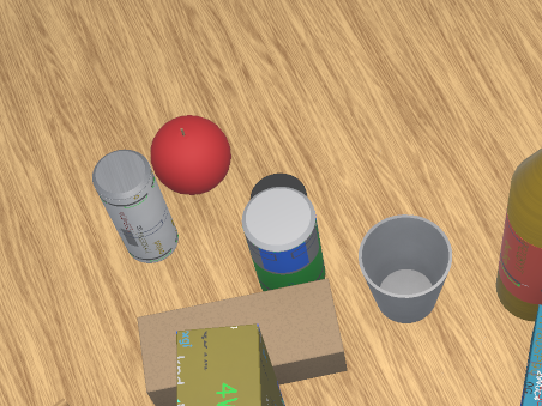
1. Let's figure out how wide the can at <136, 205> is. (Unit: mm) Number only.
50
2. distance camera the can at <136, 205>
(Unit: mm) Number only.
984
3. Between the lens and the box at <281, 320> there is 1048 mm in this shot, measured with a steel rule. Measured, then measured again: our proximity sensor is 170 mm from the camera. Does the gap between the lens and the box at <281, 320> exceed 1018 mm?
yes
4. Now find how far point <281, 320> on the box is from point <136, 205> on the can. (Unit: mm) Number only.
175
